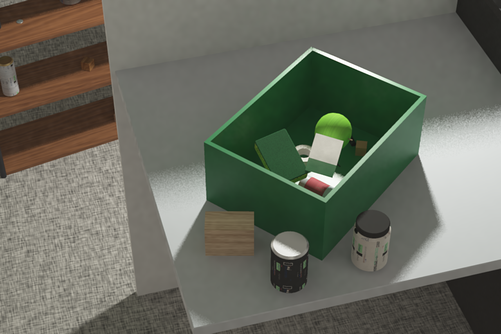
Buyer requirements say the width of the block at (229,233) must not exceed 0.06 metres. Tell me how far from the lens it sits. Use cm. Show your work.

Actual span ≈ 9.9 cm
Edge pixels: (204, 233), (253, 233)
Apparent span = 253 − 204 = 49 px
Focal length ≈ 1070 px
Depth = focal length × actual span / apparent span = 1070 × 9.9 / 49 = 216.2 cm
